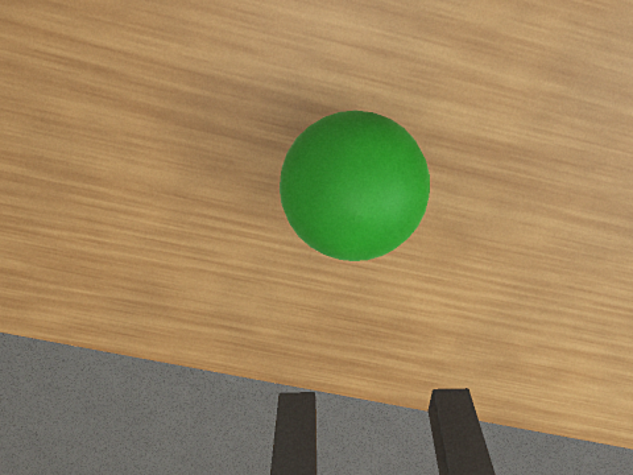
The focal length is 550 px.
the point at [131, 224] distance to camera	291mm.
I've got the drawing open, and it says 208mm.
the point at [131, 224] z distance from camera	208mm.
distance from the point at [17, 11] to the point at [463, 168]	157mm.
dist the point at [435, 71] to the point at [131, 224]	124mm.
